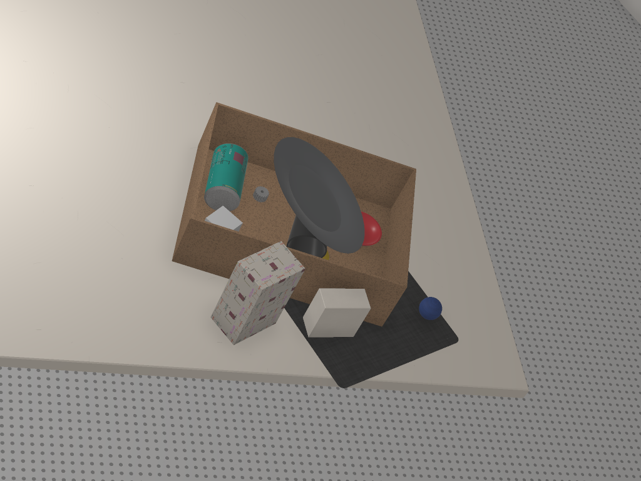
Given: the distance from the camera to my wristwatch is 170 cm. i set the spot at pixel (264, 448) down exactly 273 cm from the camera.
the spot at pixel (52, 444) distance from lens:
258 cm
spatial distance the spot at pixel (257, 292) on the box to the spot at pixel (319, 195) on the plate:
27 cm
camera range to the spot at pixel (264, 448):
273 cm
